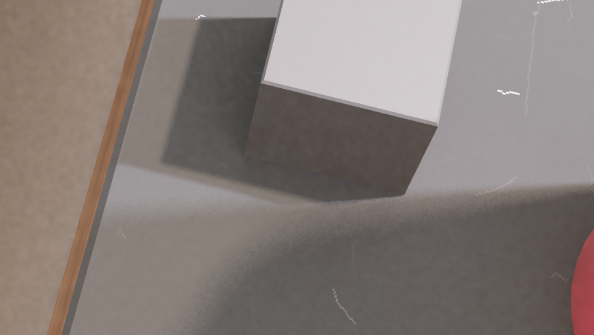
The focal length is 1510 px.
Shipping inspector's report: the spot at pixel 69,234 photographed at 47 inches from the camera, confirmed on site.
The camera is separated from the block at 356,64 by 16.1 inches.
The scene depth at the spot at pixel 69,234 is 47 inches.
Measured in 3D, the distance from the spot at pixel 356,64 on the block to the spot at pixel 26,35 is 15.3 inches.
